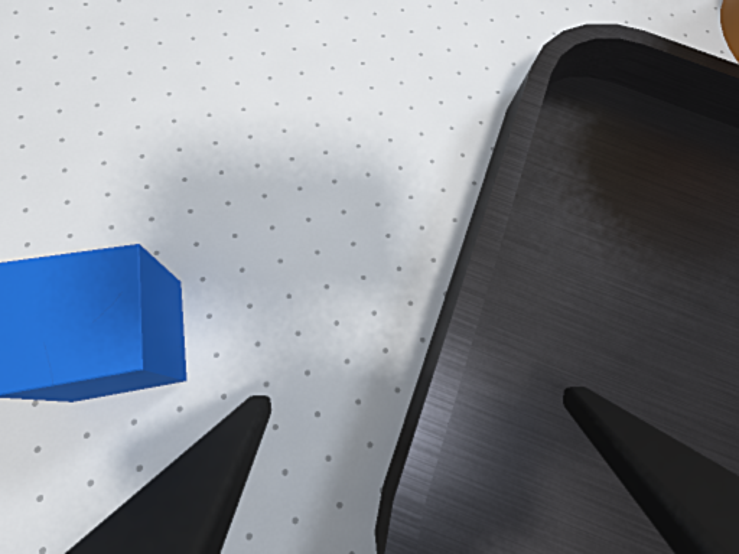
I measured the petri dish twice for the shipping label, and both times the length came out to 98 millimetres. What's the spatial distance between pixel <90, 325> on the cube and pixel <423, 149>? It's about 107 millimetres.
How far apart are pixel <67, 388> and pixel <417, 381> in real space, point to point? approx 81 millimetres
